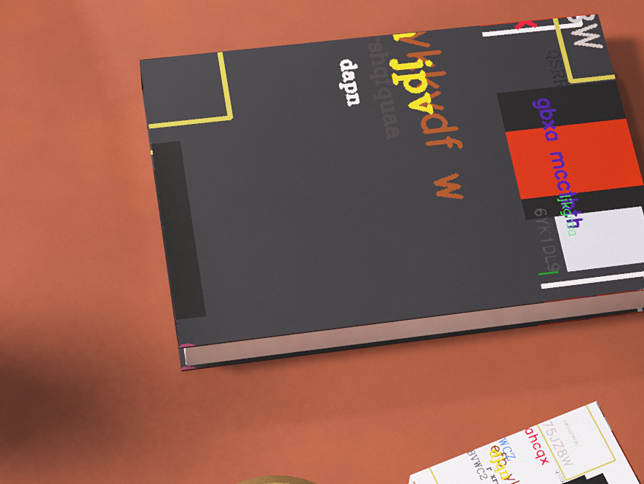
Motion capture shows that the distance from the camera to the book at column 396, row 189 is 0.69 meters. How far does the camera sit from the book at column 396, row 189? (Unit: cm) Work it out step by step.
Depth = 69.0 cm (your figure)
Answer: 69.0 cm
